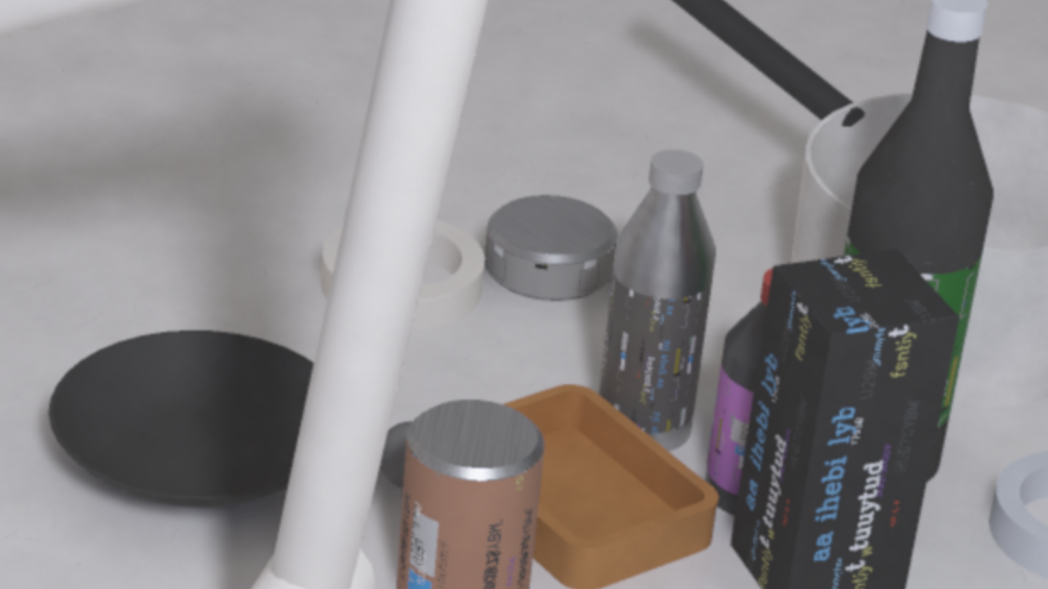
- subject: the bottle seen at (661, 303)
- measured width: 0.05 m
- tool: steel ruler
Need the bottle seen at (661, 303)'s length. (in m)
0.15

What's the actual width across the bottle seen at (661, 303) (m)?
0.05

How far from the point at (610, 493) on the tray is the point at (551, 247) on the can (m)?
0.2

